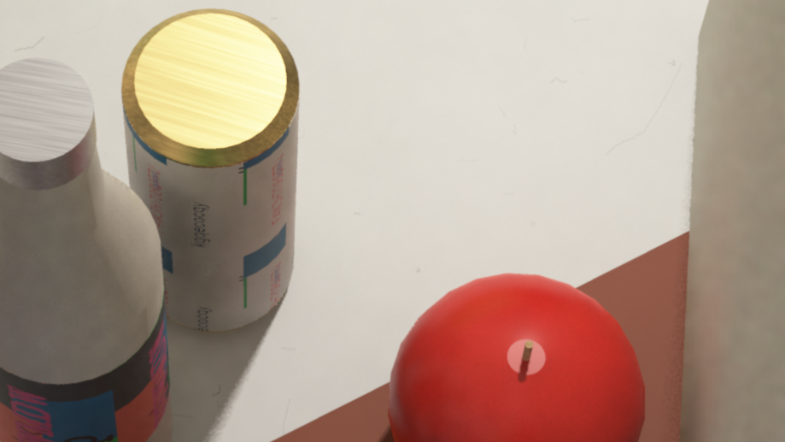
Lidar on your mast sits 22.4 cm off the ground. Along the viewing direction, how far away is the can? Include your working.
Physical size ~ 5.2 cm
Opposite edges: (128, 170), (296, 170)
Apparent size = 296 - 128 = 168 px
Focal length ~ 2930 px
Depth = focal length * physical size / apparent size = 2930 * 5.2 / 168 = 90.7 cm
